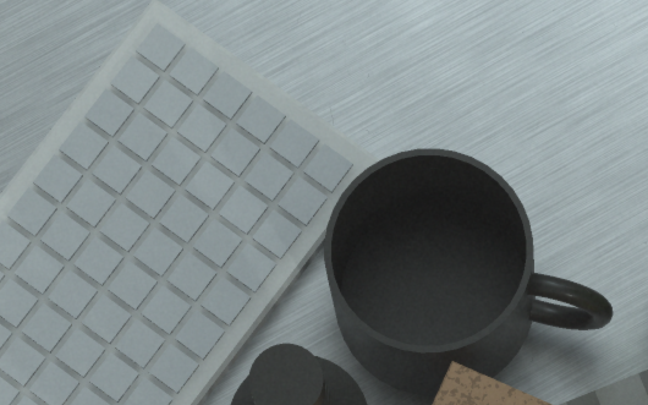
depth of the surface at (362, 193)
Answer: about 2.19 m
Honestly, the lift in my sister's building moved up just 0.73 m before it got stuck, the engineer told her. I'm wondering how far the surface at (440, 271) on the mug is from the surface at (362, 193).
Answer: about 0.08 m
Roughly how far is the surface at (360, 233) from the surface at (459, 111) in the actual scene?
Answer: about 0.08 m
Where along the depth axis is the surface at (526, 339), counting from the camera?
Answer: about 2.25 m
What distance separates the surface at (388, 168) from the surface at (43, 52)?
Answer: about 0.2 m
